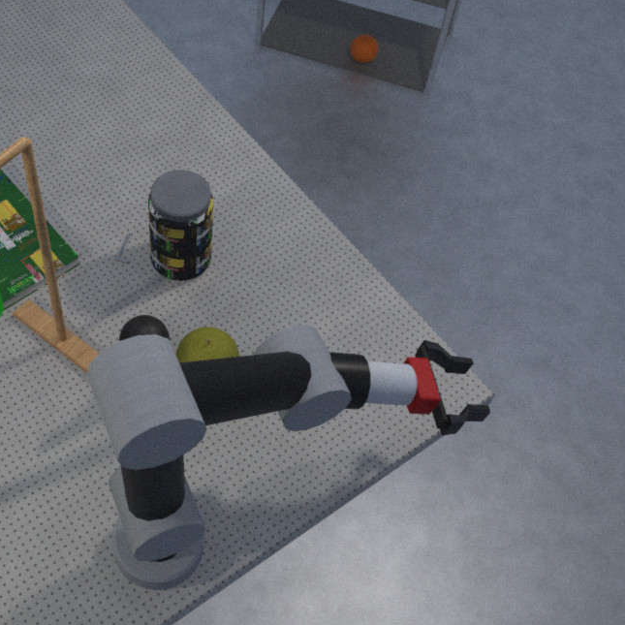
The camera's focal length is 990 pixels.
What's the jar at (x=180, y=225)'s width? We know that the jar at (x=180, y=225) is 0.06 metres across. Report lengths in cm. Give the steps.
True span = 6.0 cm (as stated)
So the width is 6.0 cm.
